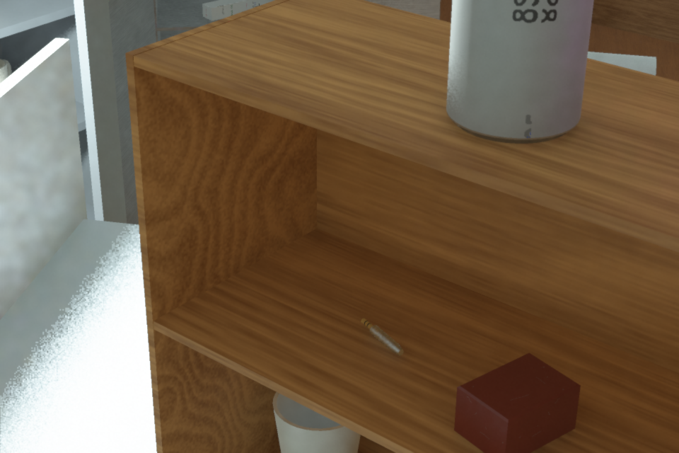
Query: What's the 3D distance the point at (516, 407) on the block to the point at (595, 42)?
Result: 433.7 centimeters
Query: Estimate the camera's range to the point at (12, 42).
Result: 248.9 centimeters
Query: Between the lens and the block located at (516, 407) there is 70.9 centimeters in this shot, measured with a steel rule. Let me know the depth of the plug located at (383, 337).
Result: 82.4 centimeters
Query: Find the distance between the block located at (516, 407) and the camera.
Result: 70.9 centimeters
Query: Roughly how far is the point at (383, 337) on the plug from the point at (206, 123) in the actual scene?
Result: 19.1 centimeters
